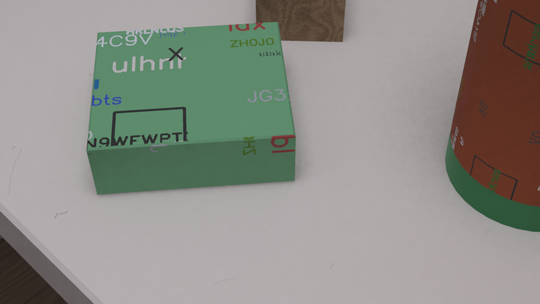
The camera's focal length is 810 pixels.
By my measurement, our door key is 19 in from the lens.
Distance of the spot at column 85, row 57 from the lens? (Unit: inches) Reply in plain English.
Roughly 15.5 in from the viewpoint.
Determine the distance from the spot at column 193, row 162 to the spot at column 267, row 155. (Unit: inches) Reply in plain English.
Around 1.2 in, point to point.
